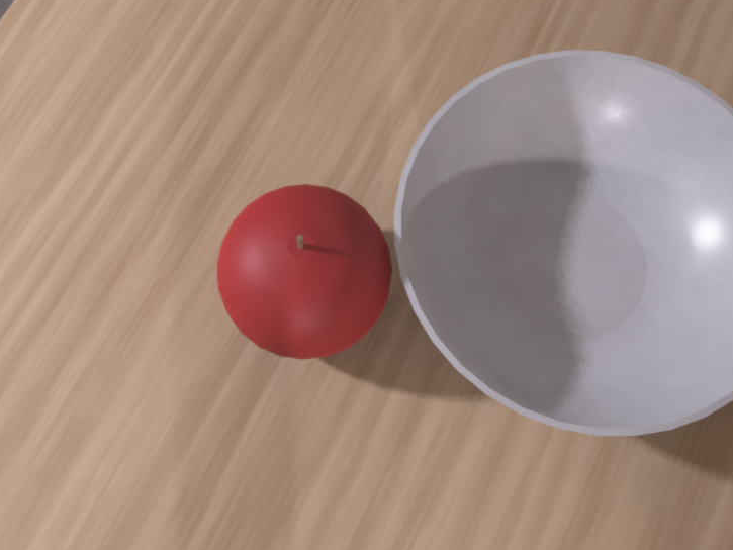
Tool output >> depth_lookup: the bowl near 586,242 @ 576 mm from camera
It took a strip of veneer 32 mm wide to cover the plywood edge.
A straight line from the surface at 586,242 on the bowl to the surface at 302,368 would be 204 mm long.
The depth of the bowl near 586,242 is 576 mm.
